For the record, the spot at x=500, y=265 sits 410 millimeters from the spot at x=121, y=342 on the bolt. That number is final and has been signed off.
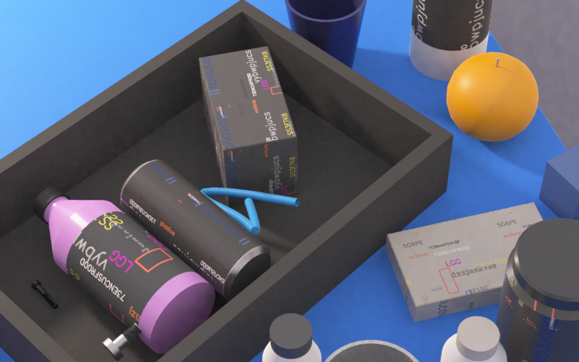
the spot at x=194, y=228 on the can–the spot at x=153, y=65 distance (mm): 257
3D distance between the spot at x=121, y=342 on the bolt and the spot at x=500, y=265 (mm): 410
